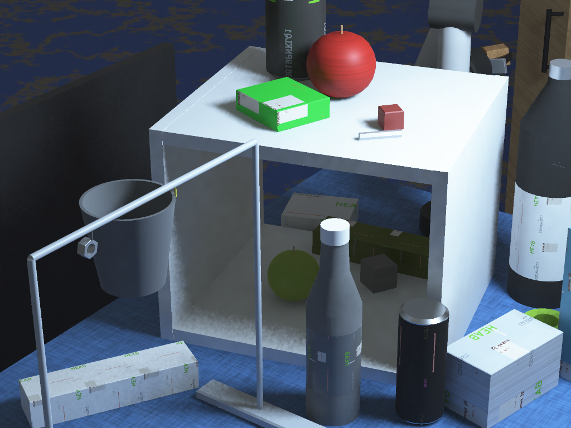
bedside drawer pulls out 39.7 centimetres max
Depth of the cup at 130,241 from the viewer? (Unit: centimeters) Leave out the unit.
117.1
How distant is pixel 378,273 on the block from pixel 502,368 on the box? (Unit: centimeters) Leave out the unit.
28.3
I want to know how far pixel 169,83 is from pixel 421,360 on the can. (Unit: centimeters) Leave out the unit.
92.9
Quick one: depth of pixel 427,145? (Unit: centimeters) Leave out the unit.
141.2
